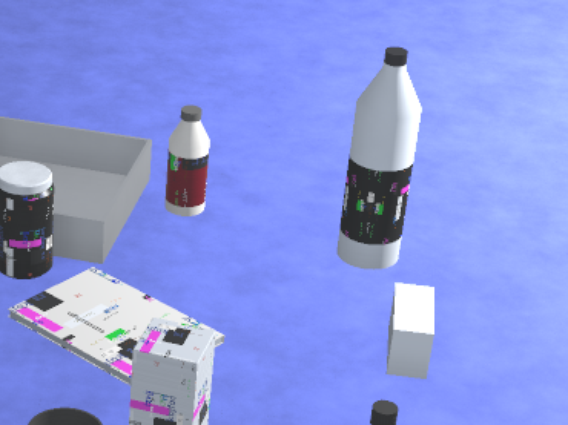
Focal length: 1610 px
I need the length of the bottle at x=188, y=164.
~0.16 metres
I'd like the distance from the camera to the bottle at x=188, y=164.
~2.35 metres
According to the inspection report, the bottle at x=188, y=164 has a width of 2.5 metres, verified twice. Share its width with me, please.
Roughly 0.06 metres. The 2.5 metres figure must have the wrong number or unit.
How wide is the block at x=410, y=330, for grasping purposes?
~0.06 metres
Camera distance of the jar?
~2.17 metres
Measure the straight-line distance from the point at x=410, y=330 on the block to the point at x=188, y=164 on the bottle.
~0.49 metres
